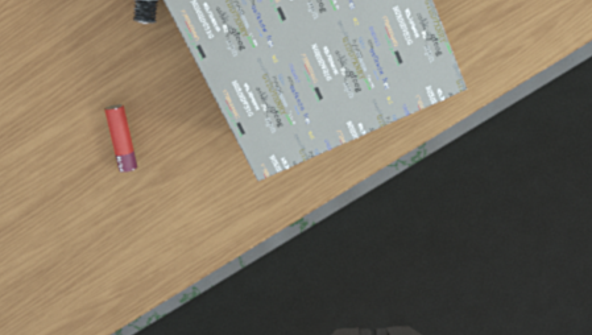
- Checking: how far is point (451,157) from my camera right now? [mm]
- 1185 mm.
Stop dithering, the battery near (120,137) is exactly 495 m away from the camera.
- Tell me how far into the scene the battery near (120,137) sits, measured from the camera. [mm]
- That 495 m doesn't fit this picture. I'd estimate 495 mm.
